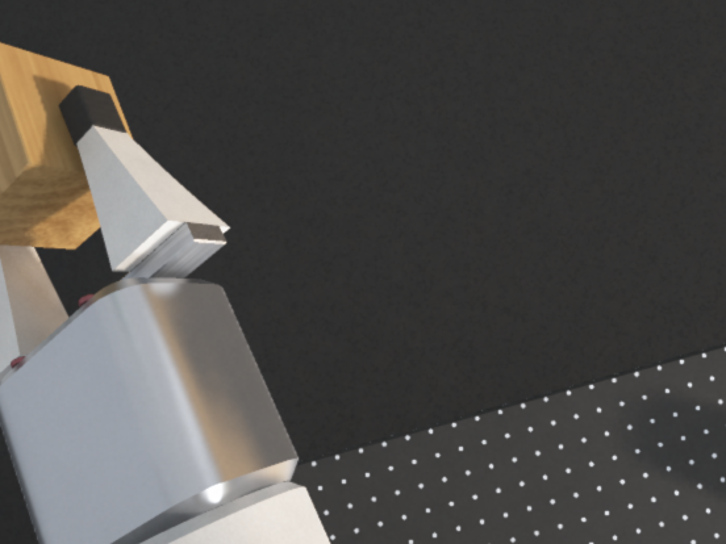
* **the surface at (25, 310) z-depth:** 216mm
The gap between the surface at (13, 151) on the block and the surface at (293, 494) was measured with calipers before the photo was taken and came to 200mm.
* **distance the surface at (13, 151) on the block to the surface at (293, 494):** 200mm
